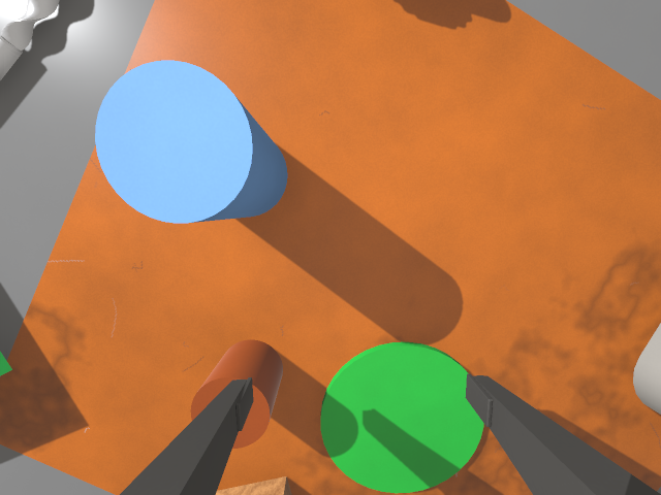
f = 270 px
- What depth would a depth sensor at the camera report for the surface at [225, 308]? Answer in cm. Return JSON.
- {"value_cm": 13.8}
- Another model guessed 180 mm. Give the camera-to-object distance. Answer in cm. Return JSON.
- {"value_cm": 13.8}
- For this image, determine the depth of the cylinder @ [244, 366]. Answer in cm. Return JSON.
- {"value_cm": 11.8}
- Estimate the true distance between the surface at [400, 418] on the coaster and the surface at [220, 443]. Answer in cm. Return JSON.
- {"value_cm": 10.2}
